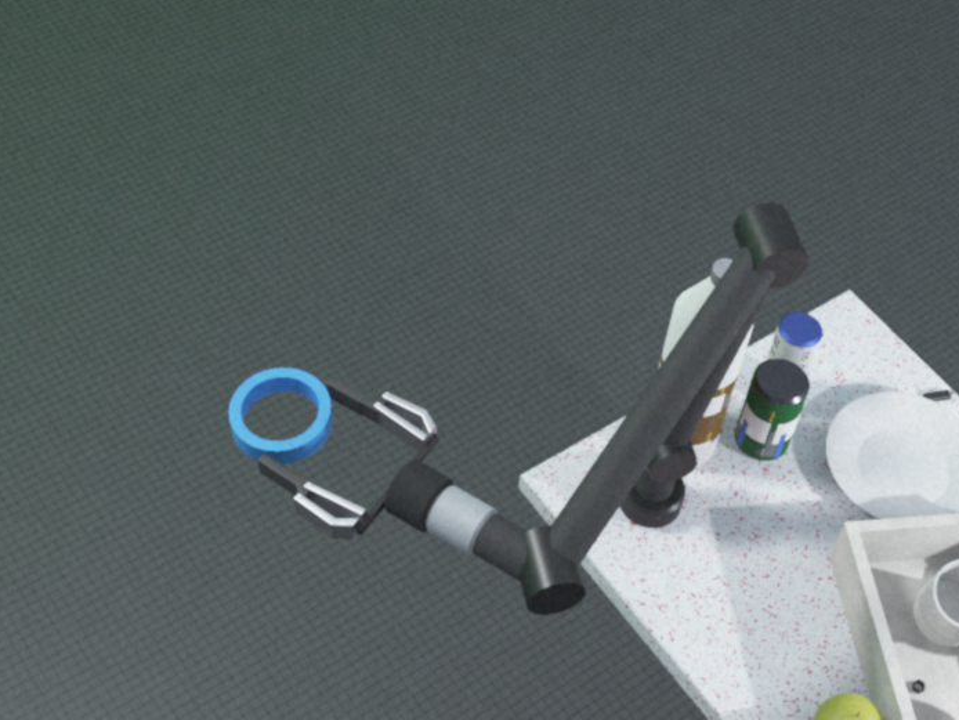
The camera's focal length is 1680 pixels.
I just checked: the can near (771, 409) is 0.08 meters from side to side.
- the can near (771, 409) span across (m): 0.08
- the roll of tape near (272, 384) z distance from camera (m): 2.13
